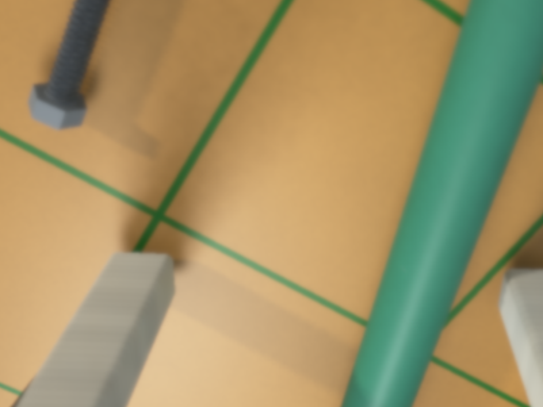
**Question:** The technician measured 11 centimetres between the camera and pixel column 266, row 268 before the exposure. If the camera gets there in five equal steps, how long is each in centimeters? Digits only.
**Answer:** 2.2

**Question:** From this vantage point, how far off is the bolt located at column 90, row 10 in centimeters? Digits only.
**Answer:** 8.7

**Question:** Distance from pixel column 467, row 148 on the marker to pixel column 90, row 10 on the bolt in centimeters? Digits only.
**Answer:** 4.9

